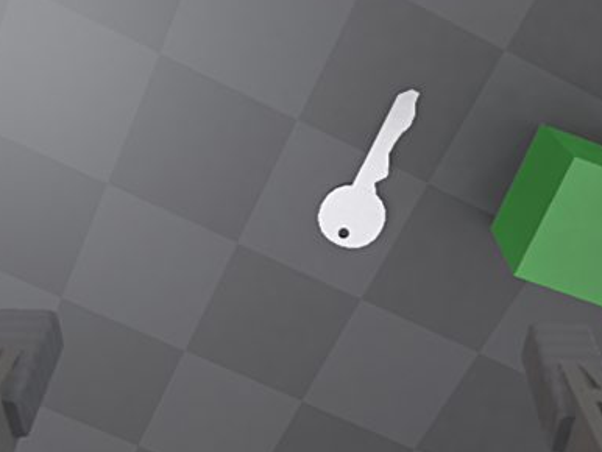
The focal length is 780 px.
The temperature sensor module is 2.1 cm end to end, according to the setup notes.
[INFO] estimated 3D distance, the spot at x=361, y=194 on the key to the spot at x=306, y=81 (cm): 3.8
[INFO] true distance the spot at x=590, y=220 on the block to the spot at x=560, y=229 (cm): 0.8
